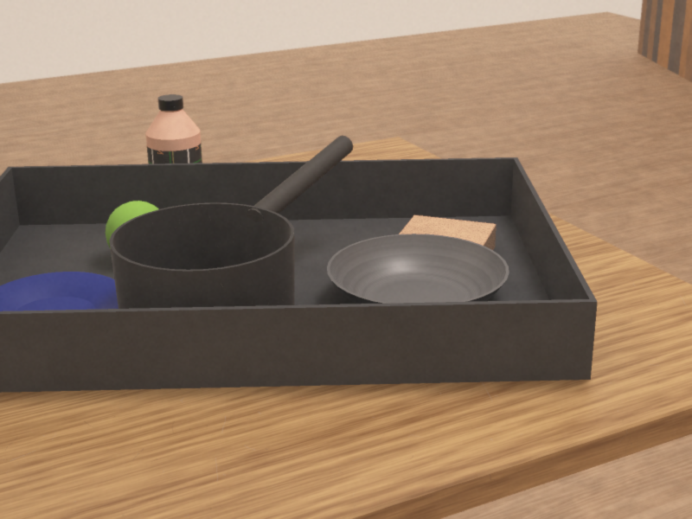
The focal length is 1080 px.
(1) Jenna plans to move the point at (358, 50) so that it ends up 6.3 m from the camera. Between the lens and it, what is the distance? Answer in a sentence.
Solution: The point at (358, 50) sits 6.052 m from the camera.
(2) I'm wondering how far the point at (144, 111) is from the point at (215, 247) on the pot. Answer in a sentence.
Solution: From the point at (215, 247) on the pot to the point at (144, 111) it is 3.964 m.
